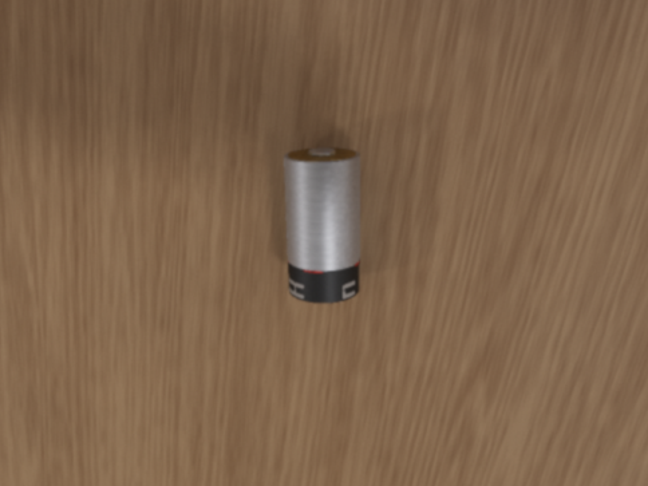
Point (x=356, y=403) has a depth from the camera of 26 centimetres.
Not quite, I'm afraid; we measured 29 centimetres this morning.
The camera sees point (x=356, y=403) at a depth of 29 centimetres.
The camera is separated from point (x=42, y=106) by 27 centimetres.
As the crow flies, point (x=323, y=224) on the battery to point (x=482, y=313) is 8 centimetres.
